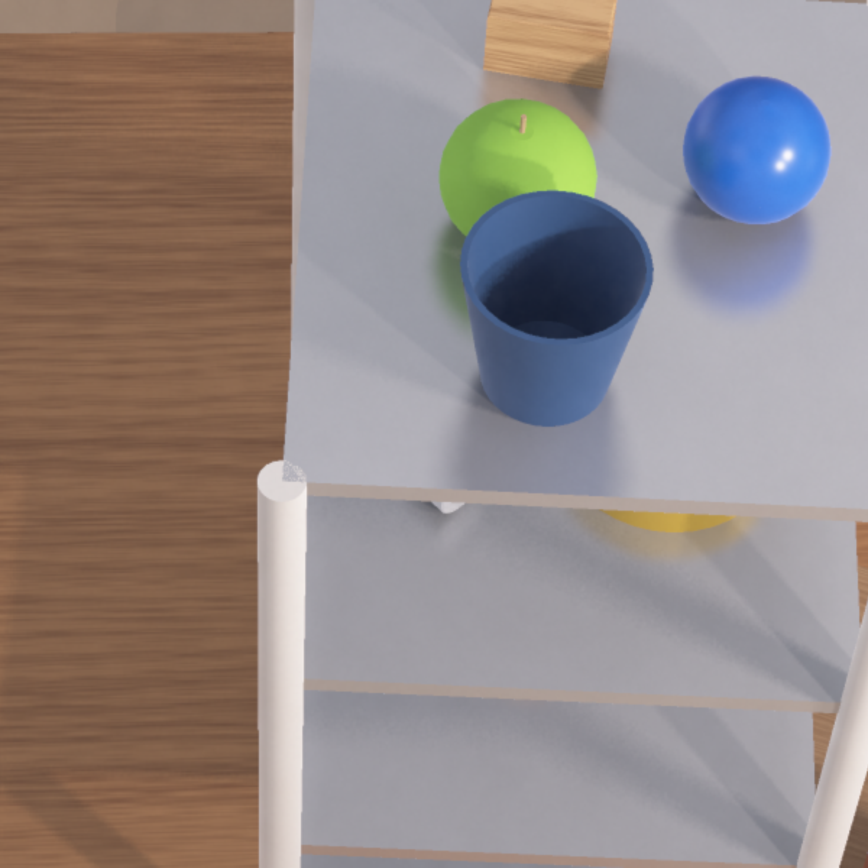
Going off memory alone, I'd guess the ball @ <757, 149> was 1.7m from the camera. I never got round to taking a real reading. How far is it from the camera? 1.54m
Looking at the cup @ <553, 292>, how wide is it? 0.08m
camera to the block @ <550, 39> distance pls 1.61m
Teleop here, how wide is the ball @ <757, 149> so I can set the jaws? 0.07m
